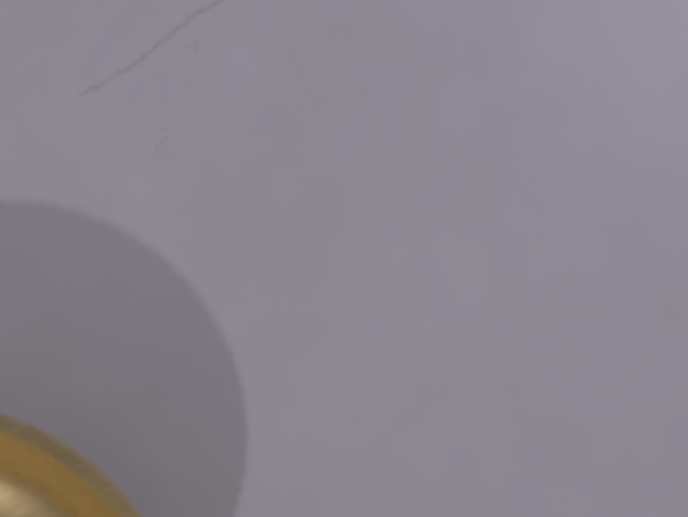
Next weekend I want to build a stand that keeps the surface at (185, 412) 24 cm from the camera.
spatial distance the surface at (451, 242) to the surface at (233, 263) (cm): 5.7
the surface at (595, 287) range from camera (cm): 25.6
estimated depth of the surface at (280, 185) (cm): 24.8
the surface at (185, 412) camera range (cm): 24.8
